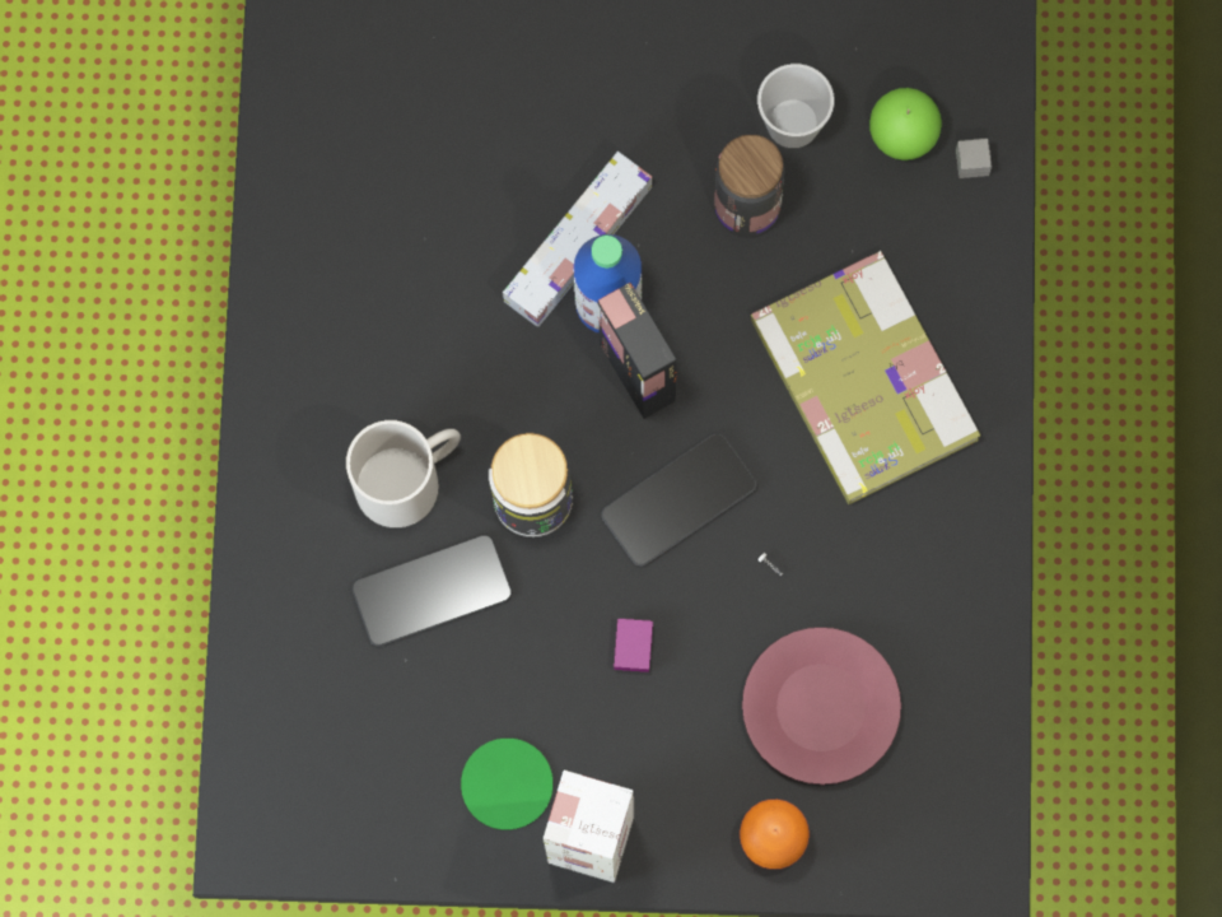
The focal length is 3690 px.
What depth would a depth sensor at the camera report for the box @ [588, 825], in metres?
3.59
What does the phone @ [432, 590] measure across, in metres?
0.08
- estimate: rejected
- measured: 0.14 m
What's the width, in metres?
0.14
